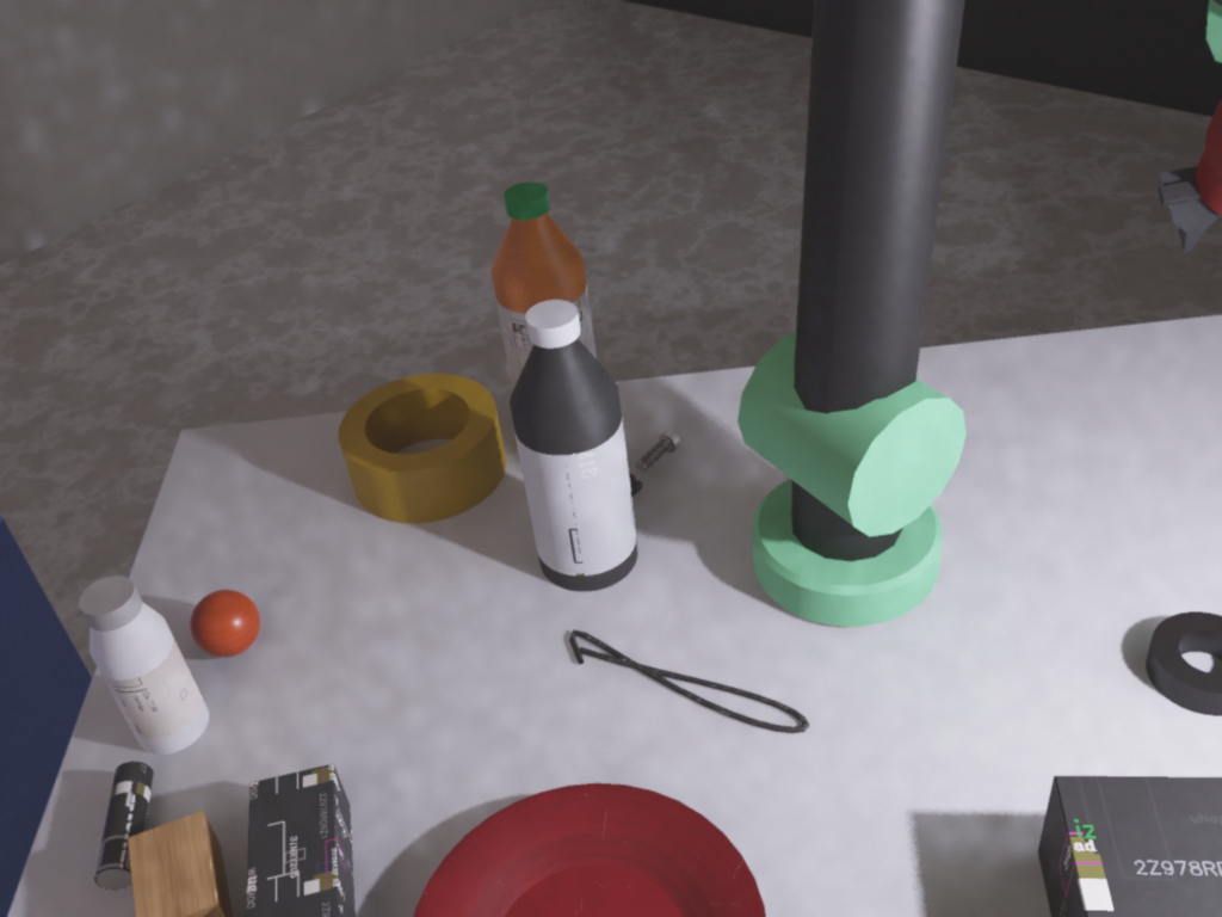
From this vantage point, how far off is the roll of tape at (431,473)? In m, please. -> 0.84
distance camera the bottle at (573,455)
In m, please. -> 0.73
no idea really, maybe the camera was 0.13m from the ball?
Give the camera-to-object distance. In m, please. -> 0.76
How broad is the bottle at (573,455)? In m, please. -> 0.06
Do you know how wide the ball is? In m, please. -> 0.04
